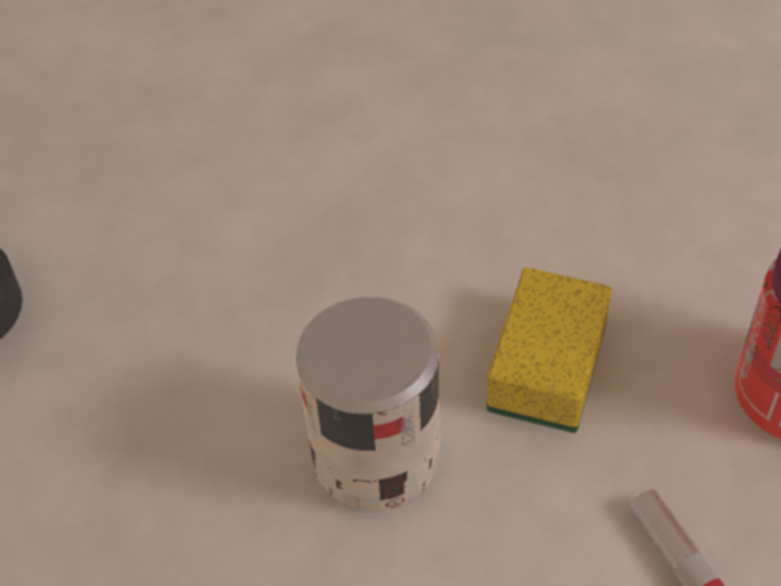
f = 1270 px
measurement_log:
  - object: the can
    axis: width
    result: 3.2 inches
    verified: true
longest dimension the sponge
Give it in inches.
4.2 inches
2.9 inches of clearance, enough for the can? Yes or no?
no
